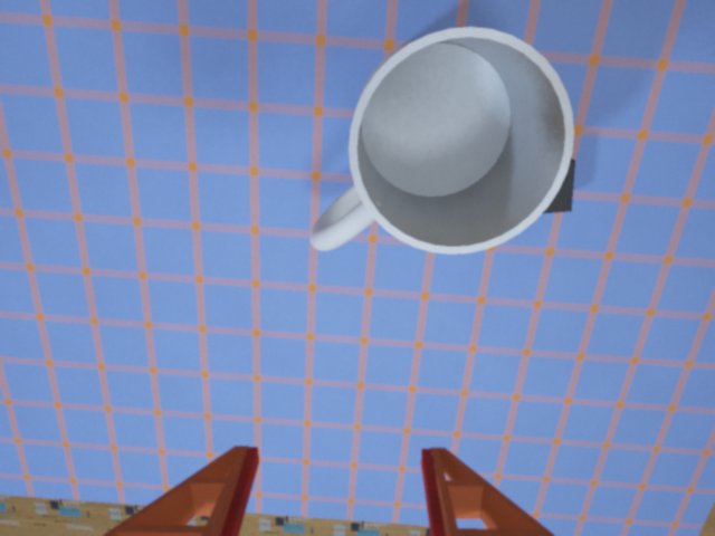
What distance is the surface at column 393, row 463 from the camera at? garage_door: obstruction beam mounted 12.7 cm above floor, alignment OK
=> The camera is 34.9 cm from the surface at column 393, row 463.
